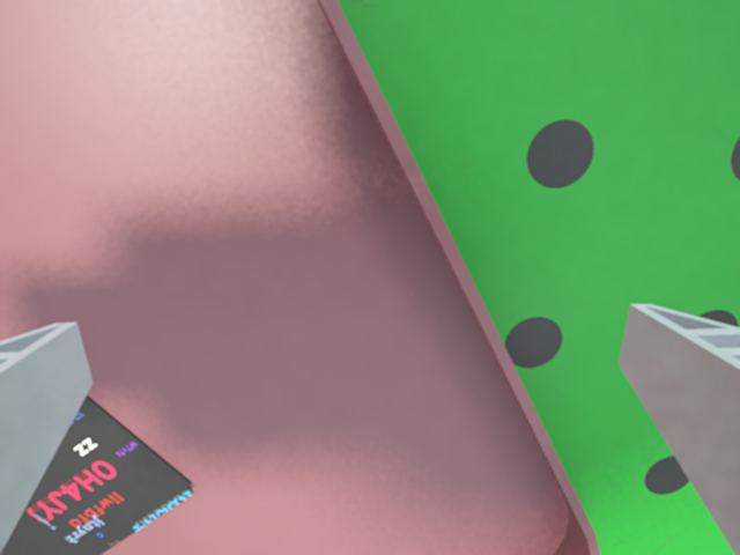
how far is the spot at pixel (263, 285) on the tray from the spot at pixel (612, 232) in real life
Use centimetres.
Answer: about 7.8 cm
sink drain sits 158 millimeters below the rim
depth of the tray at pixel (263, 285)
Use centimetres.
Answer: about 11.6 cm
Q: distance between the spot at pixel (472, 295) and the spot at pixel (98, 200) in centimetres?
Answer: about 7.5 cm
